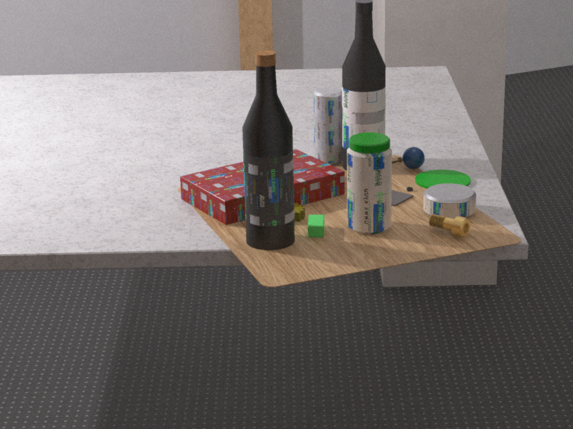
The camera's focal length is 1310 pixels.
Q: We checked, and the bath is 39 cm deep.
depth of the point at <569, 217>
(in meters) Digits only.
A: 3.97
